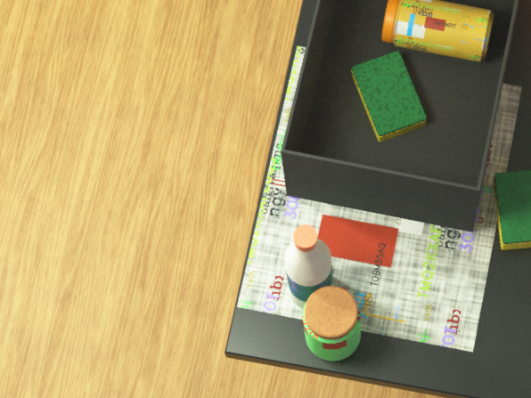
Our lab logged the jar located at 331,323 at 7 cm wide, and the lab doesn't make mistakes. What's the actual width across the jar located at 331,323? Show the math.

Actual size = 7.0 cm (given)
There's nothing to calculate: the width is 7.0 cm.
